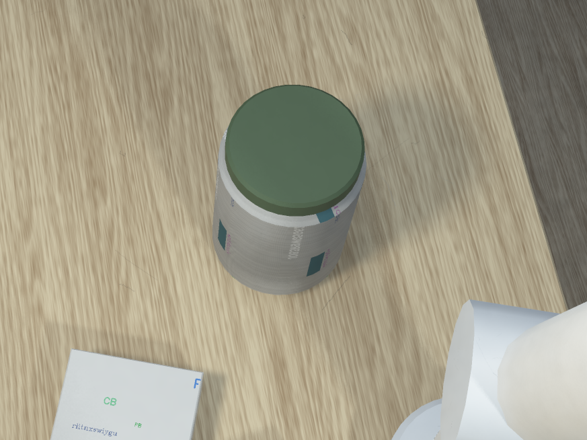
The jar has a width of 8.2 cm.
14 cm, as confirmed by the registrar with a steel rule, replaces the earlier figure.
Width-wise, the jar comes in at 14 cm.
